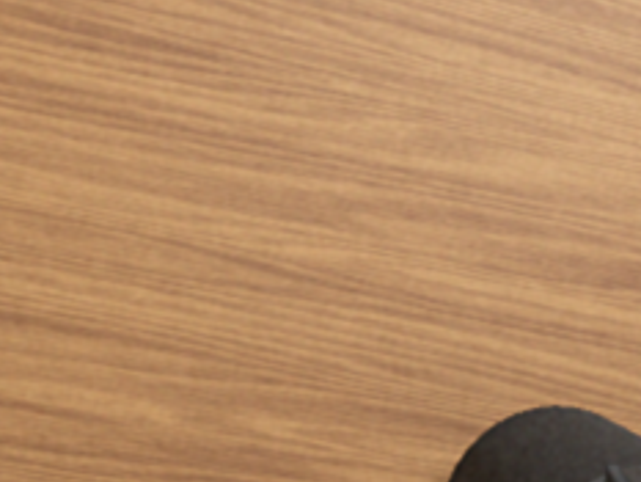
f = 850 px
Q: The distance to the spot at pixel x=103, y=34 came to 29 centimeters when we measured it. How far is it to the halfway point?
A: It works out to 14.5 centimeters.
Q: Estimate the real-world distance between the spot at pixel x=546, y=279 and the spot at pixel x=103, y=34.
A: The 3D distance between the spot at pixel x=546, y=279 and the spot at pixel x=103, y=34 comes to 17.4 centimeters.
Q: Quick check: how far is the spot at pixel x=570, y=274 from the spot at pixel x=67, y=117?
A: A straight line from the spot at pixel x=570, y=274 to the spot at pixel x=67, y=117 would be 18.3 centimeters long.
